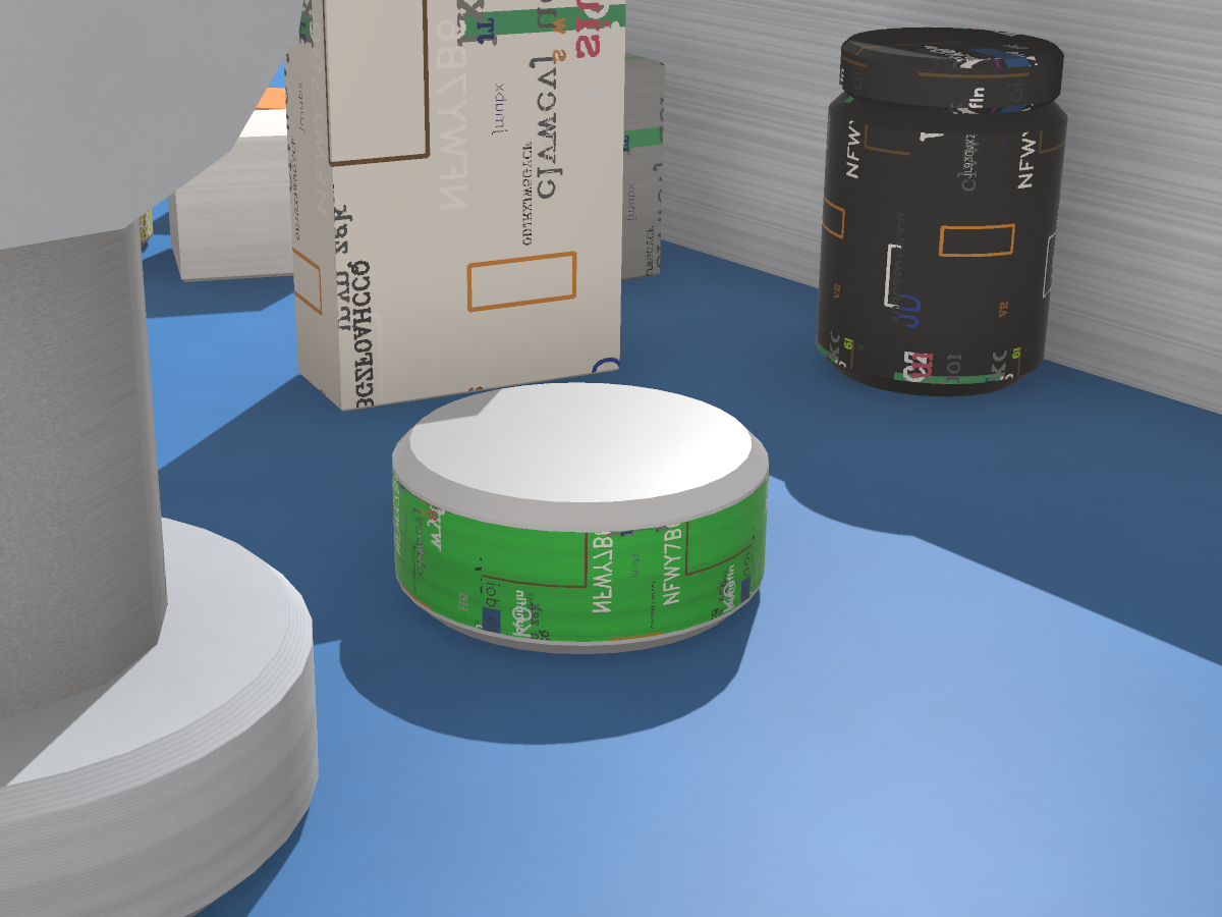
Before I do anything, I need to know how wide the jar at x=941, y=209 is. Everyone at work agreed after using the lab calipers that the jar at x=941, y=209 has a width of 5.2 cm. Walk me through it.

Actual size = 5.2 cm (from the question)
Answer: 5.2 cm
